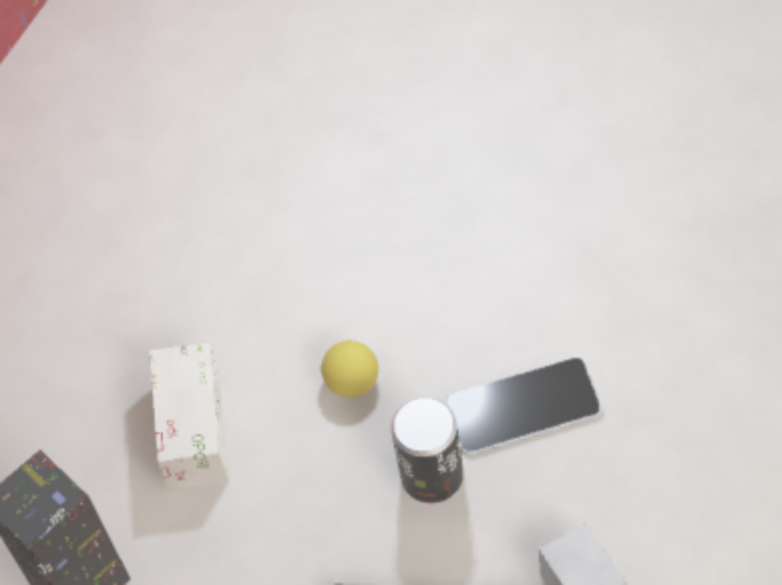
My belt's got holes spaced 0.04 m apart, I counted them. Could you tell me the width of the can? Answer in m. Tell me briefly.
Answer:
It measures about 0.06 m.
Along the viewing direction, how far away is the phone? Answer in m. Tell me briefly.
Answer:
Somewhere near 2.38 m.
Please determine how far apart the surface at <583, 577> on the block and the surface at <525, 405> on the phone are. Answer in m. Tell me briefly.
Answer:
It's about 0.24 m.
